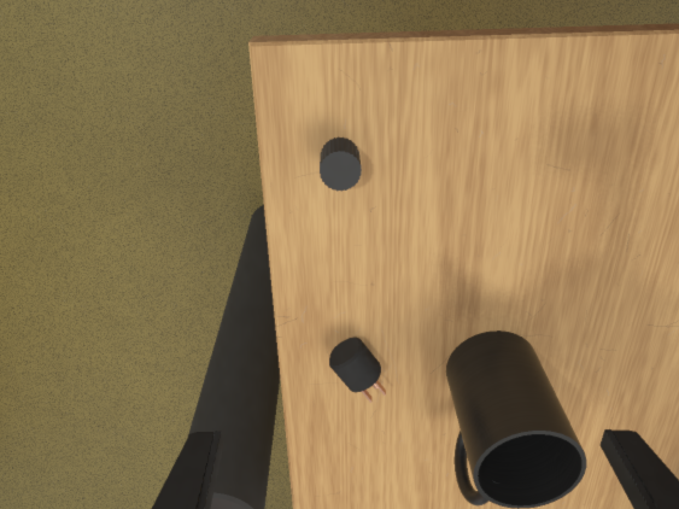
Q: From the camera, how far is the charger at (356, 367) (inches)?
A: 16.7 in
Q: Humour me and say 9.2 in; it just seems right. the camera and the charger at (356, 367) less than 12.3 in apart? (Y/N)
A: N
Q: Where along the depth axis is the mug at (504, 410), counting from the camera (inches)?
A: 14.8 in
